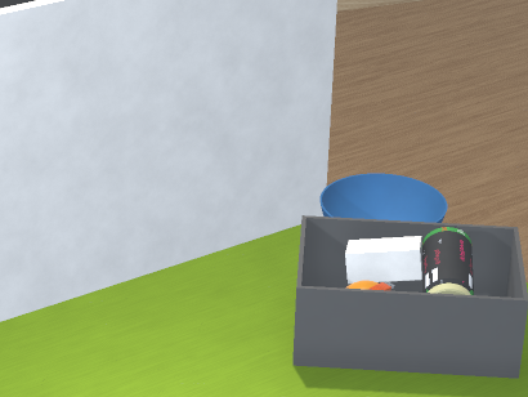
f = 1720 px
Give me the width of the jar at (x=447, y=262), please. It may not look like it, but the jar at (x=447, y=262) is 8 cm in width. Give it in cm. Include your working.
Actual size = 8.0 cm (as stated)
There's nothing to calculate: the width is 8.0 cm.
